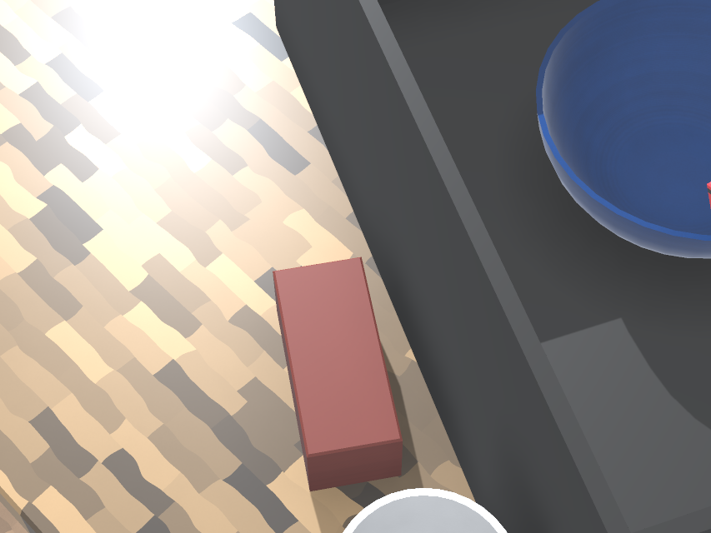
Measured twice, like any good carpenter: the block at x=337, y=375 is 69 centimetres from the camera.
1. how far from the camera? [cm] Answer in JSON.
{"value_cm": 69}
